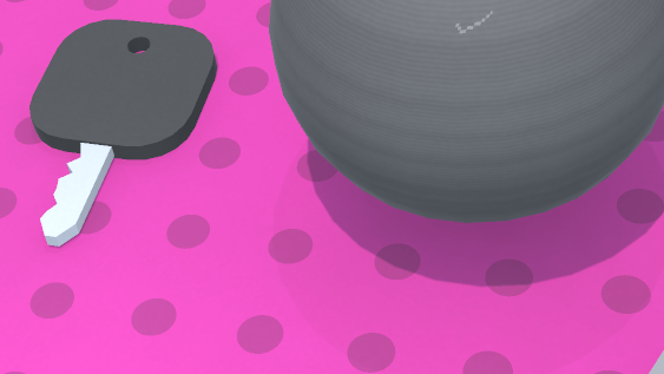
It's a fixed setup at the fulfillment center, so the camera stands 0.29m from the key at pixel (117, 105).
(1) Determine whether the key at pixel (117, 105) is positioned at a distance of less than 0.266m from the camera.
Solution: No
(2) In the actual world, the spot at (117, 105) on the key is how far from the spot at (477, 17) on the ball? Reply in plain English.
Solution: Straight line: 0.092m.
